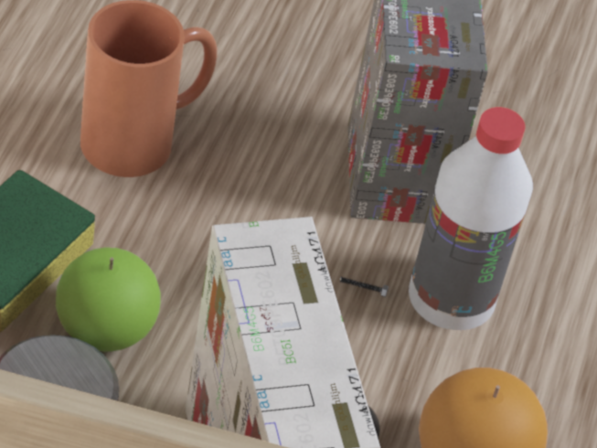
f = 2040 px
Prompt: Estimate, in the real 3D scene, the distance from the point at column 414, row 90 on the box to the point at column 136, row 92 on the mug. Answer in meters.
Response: 0.2 m

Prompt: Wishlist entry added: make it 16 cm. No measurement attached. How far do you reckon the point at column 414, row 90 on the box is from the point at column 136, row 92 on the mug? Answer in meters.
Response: 0.2 m

